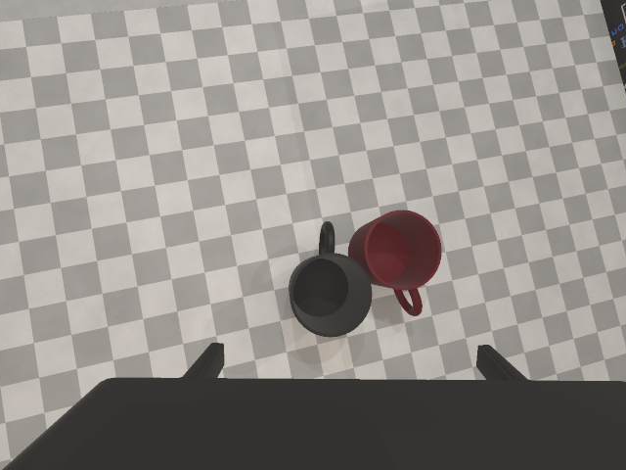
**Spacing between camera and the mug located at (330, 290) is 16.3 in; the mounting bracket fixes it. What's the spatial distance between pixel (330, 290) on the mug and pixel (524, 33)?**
Roughly 18.7 in.

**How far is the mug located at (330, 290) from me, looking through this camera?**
16.3 in.

